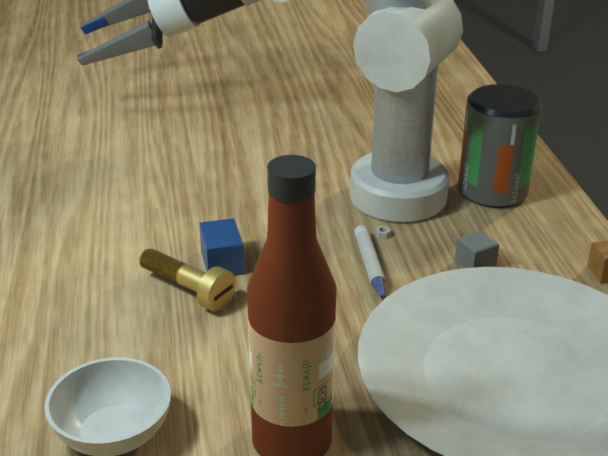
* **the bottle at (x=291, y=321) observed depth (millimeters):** 618
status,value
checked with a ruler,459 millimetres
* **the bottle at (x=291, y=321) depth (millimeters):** 459
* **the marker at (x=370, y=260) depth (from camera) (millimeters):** 659
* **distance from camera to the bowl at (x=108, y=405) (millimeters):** 546
